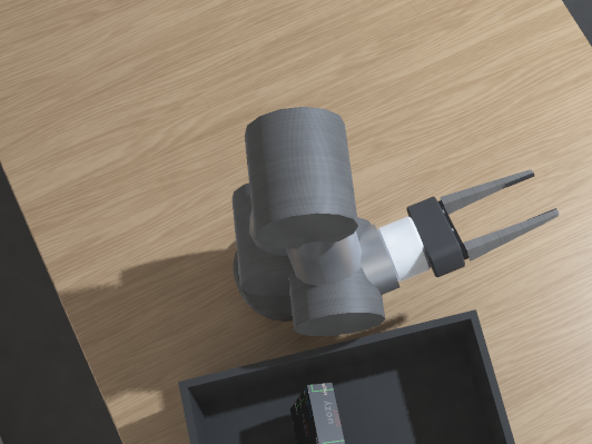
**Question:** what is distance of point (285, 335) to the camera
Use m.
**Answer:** Somewhere near 1.321 m.

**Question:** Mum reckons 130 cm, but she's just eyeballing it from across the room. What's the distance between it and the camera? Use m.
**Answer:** 1.321 m.

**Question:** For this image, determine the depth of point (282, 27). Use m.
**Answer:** 1.481 m or so.

